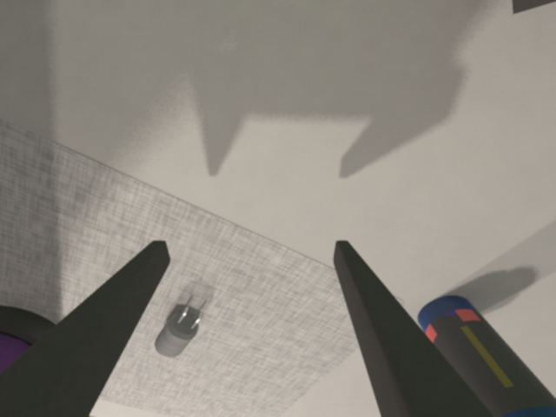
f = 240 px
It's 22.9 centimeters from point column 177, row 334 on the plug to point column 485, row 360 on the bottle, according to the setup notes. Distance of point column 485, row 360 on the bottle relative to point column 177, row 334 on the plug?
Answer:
22.9 centimeters
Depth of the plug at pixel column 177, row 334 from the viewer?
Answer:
19.7 centimeters
